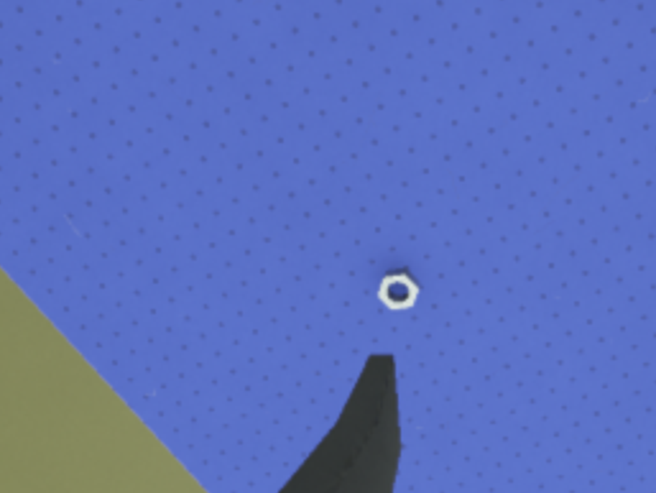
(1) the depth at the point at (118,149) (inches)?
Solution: 15.2 inches
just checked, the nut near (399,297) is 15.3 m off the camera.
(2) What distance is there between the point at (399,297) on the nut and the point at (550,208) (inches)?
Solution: 2.5 inches
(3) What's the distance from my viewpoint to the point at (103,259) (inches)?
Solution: 15.9 inches
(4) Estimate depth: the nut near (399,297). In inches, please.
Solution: That 15.3 m doesn't fit this picture. I'd estimate 15.3 inches.
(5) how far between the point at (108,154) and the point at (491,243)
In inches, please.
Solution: 5.4 inches
